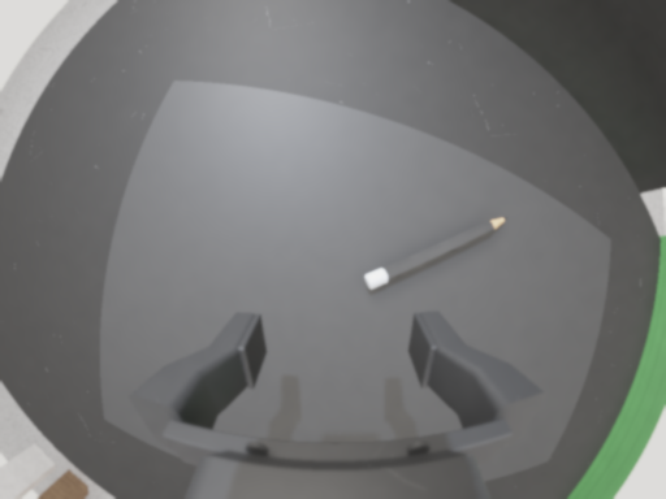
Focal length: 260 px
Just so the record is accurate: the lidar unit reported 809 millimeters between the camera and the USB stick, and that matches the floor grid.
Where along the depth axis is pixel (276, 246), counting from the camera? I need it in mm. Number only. 184
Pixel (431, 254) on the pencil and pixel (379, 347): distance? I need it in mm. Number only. 80
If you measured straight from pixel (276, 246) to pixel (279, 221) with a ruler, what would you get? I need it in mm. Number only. 18
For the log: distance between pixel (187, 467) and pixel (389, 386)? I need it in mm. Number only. 211
